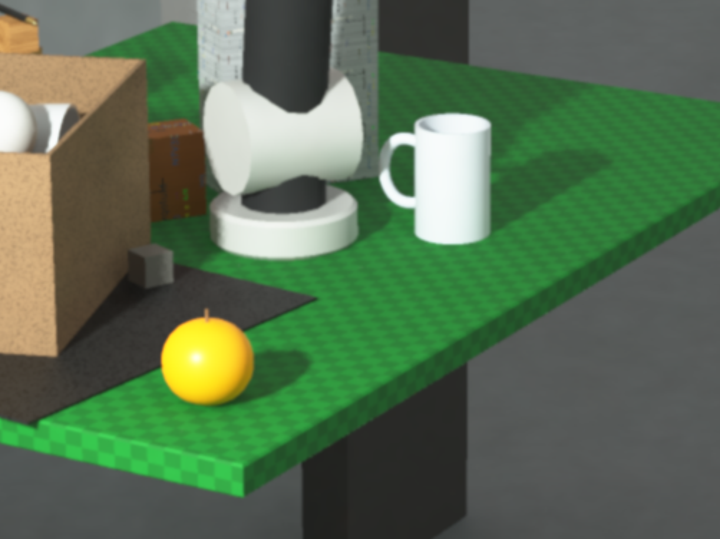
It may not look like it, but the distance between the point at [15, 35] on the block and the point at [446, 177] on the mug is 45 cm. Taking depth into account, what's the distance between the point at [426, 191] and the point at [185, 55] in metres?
I get 0.69 m.
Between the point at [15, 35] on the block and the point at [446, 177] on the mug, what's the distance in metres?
It comes to 0.45 m.
